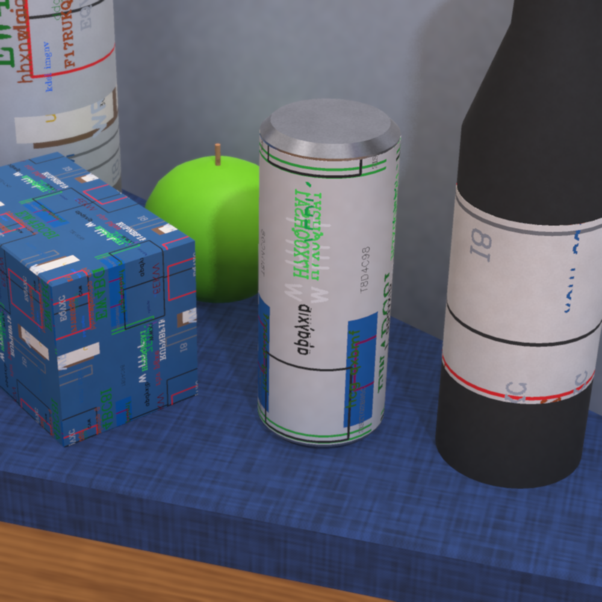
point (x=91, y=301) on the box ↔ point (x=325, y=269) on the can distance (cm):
9.3
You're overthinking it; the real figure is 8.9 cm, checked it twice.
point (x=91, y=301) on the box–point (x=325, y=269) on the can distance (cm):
8.9
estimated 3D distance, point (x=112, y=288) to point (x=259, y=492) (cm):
9.3
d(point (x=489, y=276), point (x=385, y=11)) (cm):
14.4
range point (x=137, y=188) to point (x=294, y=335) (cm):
24.7
